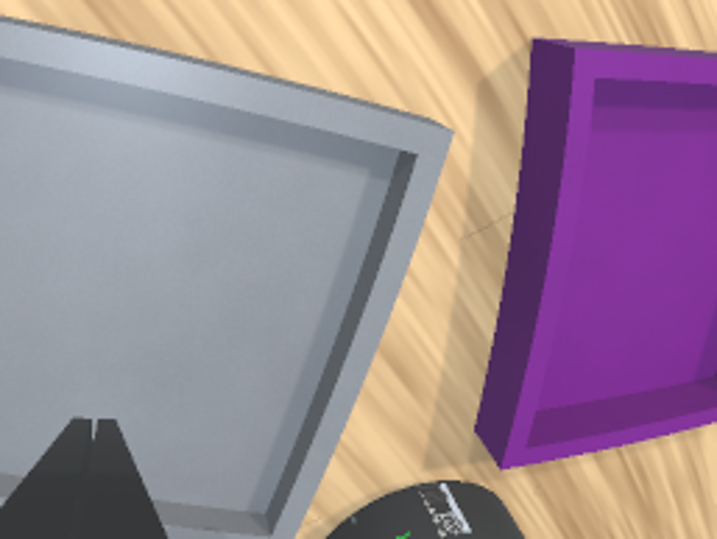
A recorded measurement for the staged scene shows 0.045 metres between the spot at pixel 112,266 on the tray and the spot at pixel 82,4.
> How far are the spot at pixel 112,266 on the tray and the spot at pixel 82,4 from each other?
0.045 metres.
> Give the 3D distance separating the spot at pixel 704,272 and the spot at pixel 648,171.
0.035 metres.
